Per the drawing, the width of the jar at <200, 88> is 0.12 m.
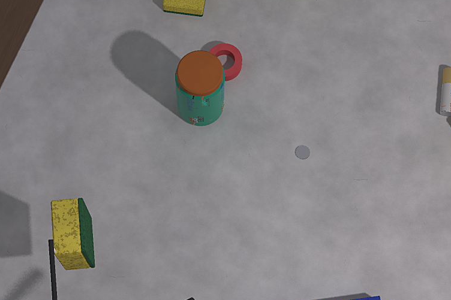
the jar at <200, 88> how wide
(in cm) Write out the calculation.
True size: about 12.0 cm (from the question)
So the width is 12.0 cm.
